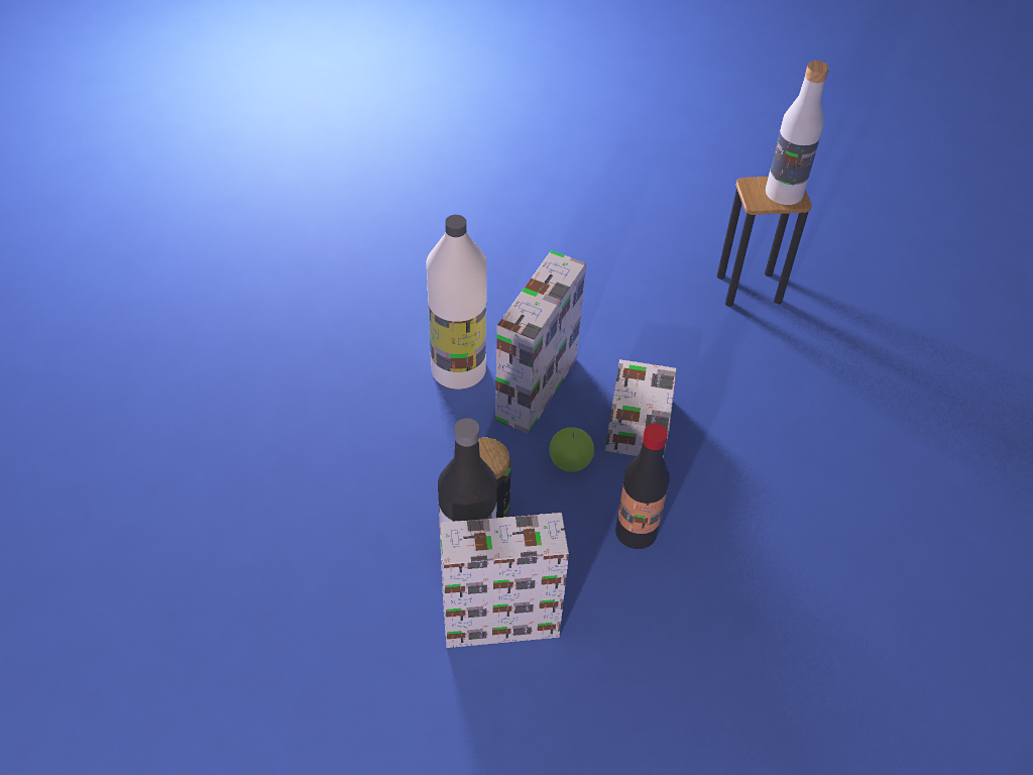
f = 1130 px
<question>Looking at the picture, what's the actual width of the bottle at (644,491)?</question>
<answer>0.06 metres</answer>
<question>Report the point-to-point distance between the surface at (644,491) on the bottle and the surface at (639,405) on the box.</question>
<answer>0.21 metres</answer>
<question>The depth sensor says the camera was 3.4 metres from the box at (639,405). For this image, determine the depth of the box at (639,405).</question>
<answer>3.4 metres</answer>
